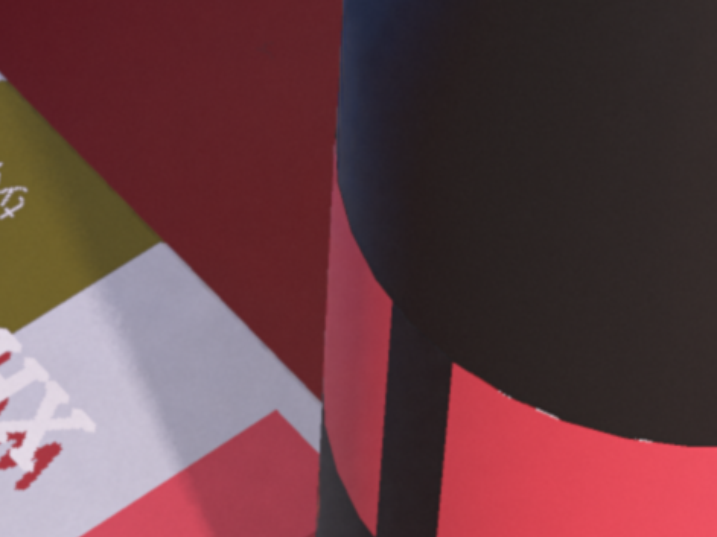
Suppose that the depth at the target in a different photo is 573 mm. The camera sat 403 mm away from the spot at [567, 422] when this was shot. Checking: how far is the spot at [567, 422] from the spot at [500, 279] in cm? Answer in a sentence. It comes to 1.9 cm.
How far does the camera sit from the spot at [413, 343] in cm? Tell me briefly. 41.1 cm from the camera.
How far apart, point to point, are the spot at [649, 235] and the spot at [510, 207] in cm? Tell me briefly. Straight line: 1.3 cm.
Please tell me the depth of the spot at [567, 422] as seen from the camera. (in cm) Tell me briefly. Depth: 40.3 cm.
